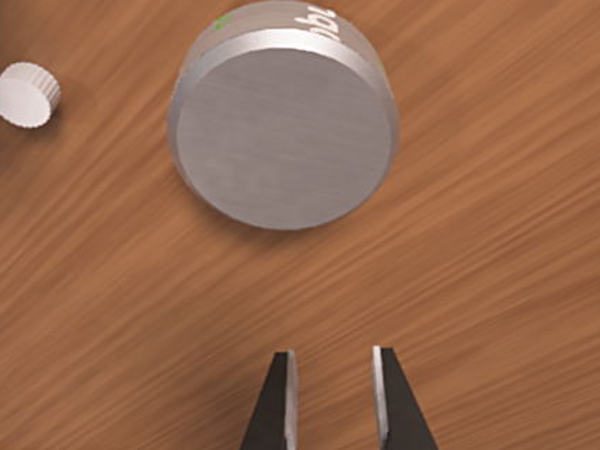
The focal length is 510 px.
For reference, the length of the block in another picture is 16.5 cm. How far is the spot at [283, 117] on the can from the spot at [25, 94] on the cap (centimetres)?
9.7
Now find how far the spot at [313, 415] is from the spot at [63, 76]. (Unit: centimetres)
29
